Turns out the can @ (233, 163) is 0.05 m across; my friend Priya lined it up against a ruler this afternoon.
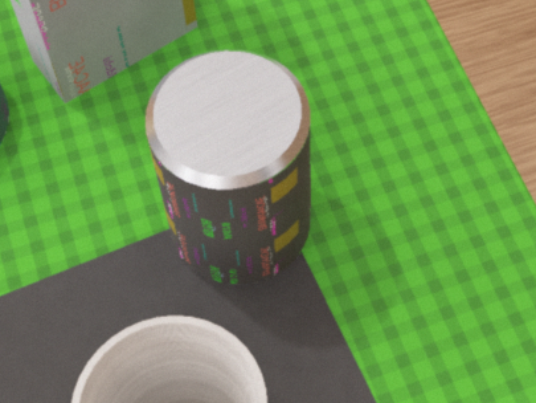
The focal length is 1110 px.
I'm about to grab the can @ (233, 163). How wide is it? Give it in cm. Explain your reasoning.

Actual size = 5.0 cm, as given
There's nothing to calculate: the width is 5.0 cm.
